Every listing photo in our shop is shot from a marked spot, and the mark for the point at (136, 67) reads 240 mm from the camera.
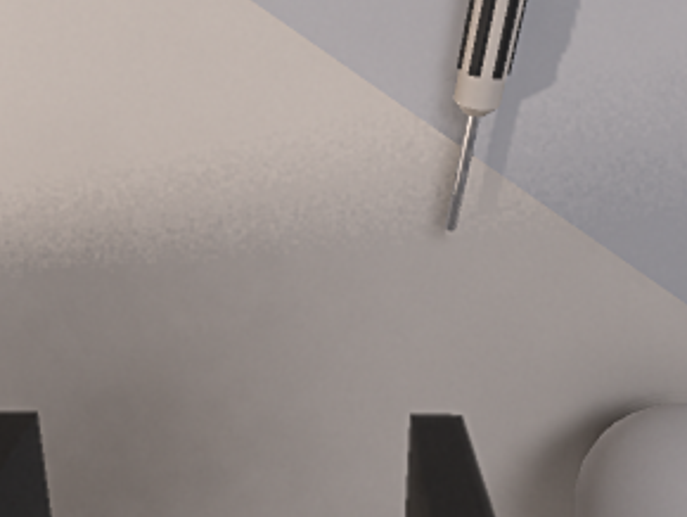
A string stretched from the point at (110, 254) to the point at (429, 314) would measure 111 mm.
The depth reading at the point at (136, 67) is 240 mm.
